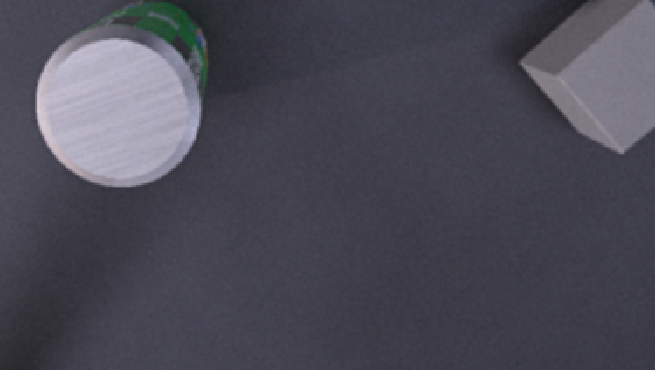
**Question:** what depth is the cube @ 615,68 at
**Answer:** About 362 mm.

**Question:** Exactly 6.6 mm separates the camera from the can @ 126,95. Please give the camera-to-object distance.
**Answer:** I think there's been a mix-up: it looks like 253 mm, not 6.6 mm.

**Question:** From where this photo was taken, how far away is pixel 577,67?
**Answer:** Maybe 359 mm.

